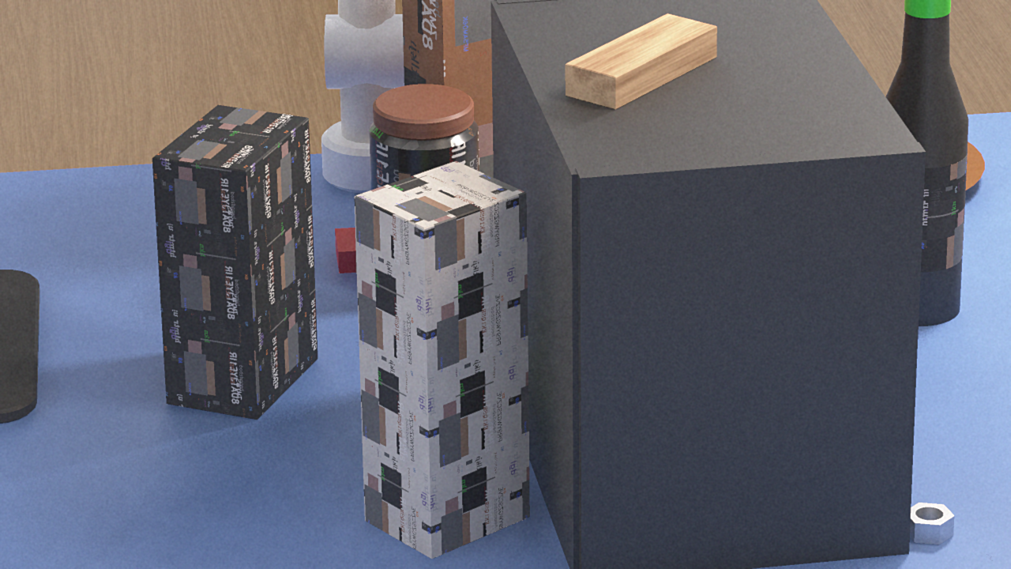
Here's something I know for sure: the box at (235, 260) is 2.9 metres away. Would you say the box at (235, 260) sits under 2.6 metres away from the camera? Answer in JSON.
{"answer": false}
